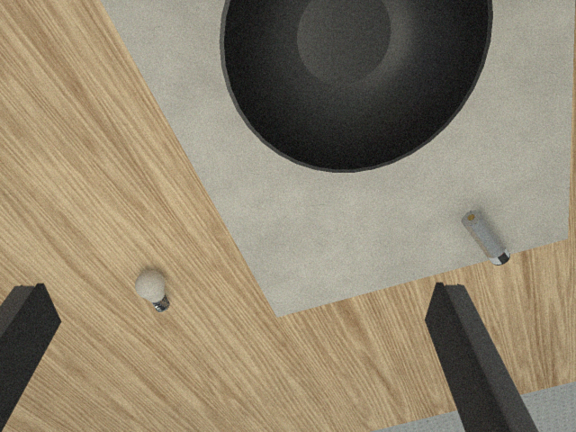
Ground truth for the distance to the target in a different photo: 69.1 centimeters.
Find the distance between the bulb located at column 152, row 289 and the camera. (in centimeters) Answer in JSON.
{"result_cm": 44}
